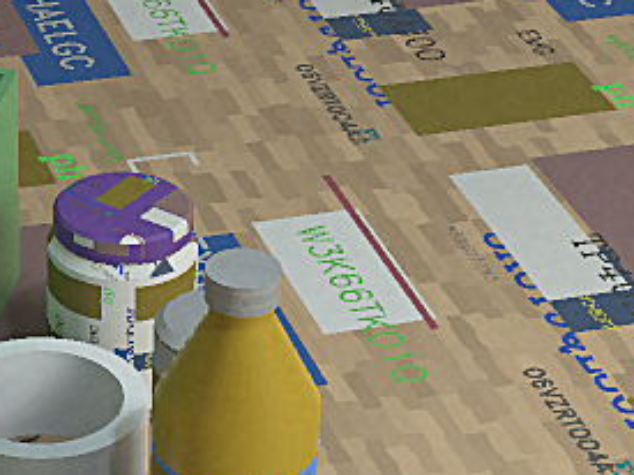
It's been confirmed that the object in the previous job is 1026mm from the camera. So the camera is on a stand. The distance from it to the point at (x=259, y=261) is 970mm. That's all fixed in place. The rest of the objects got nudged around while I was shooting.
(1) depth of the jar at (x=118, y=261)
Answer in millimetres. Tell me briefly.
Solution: The depth at the jar at (x=118, y=261) is 1164mm.
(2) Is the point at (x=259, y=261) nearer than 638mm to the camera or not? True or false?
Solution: false
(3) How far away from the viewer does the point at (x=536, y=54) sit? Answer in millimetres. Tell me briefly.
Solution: The depth at the point at (x=536, y=54) is 1545mm.
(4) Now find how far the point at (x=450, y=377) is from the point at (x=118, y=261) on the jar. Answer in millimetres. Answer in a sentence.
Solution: As the crow flies, the point at (x=118, y=261) on the jar to the point at (x=450, y=377) is 182mm.
